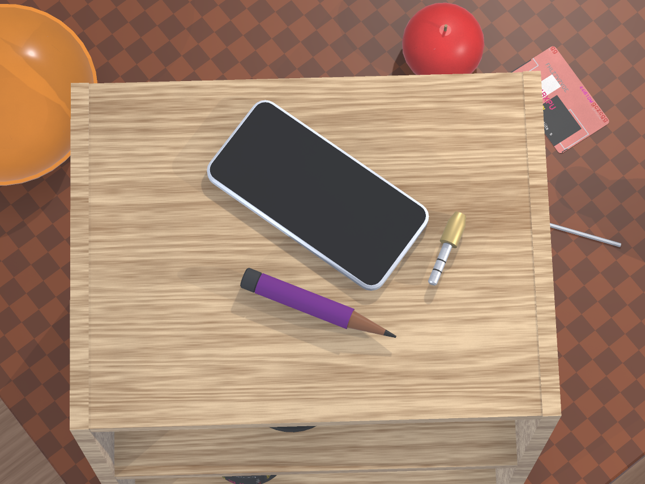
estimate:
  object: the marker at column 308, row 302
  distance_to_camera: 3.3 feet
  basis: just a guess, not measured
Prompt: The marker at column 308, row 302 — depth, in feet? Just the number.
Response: 4.7

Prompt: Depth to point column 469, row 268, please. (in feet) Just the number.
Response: 4.7

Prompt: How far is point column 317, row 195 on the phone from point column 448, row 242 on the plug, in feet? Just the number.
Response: 0.3

